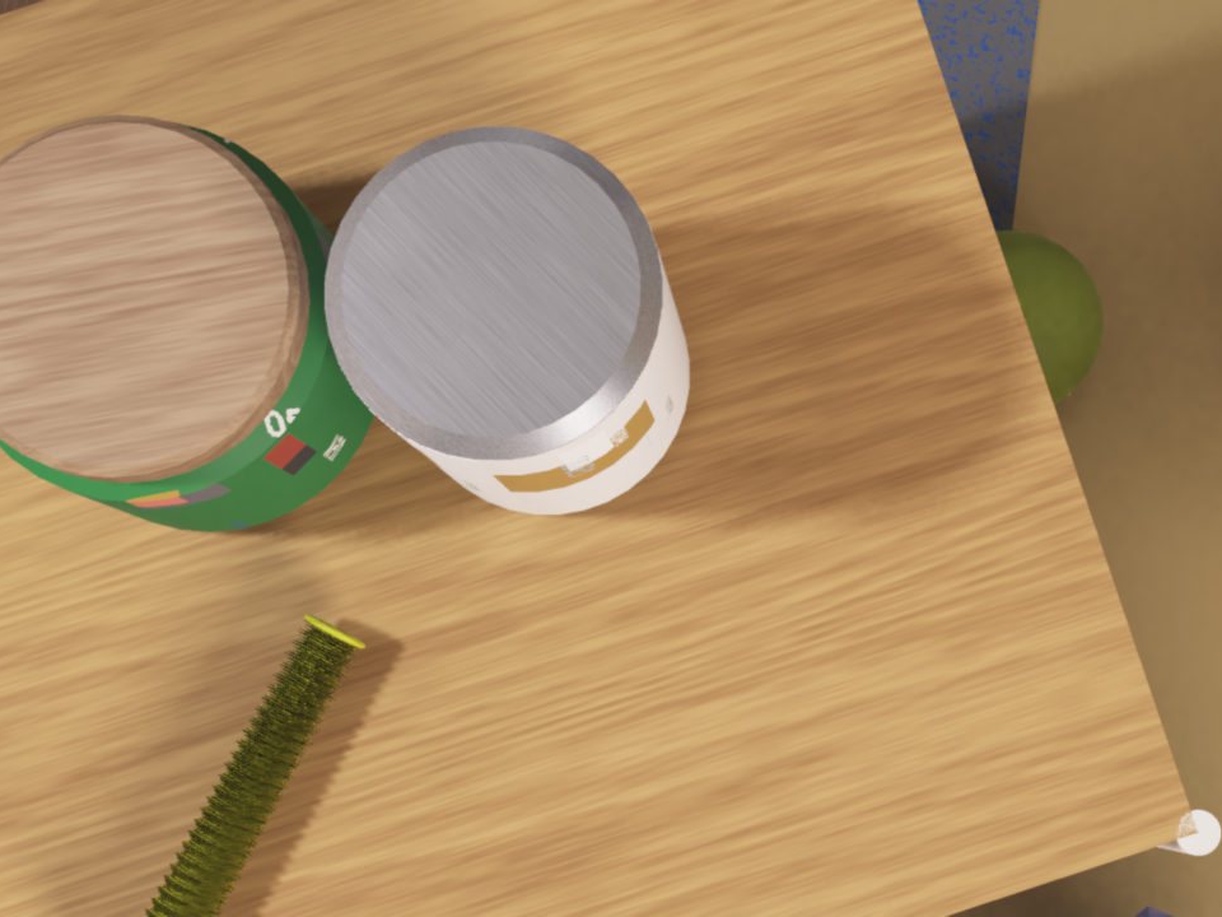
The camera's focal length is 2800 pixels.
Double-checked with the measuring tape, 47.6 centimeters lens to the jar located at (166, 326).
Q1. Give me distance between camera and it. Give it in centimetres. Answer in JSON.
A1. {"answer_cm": 47.6}

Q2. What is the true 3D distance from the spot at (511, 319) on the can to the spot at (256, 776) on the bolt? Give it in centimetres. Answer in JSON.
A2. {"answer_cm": 12.8}

